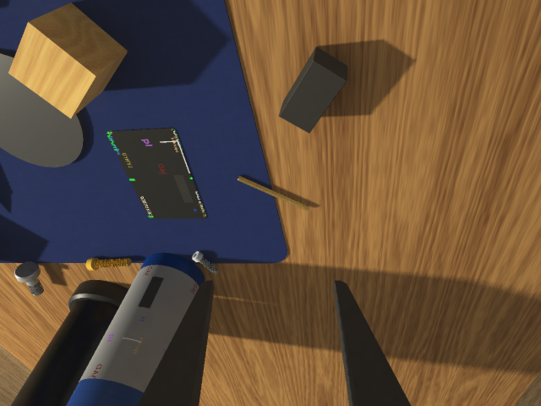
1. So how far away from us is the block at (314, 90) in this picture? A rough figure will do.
Roughly 20 centimeters.
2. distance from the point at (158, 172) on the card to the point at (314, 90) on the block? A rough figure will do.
Roughly 14 centimeters.
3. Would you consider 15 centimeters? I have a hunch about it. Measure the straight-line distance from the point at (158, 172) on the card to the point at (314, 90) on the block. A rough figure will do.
Roughly 14 centimeters.
